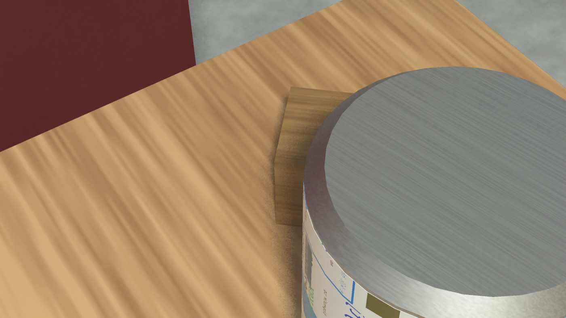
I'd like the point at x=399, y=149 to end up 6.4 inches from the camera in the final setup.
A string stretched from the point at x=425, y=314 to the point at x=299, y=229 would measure 6.2 inches.
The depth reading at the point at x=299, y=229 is 12 inches.
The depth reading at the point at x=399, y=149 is 6.6 inches.
